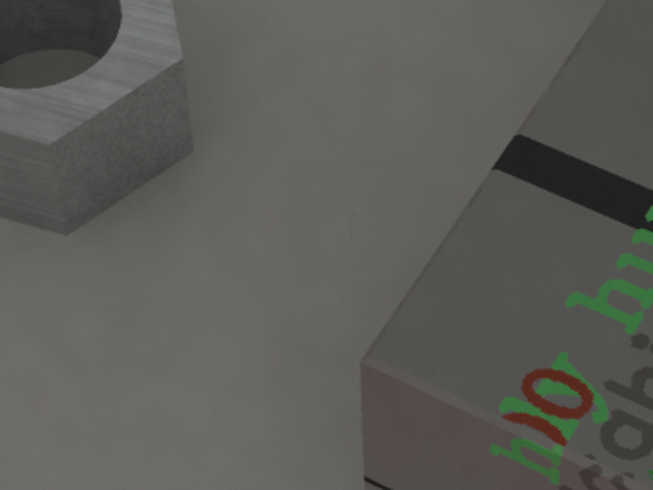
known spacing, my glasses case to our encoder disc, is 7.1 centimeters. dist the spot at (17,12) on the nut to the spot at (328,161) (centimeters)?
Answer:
5 cm.
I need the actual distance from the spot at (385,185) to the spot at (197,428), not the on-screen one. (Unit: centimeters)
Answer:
4.6 cm.
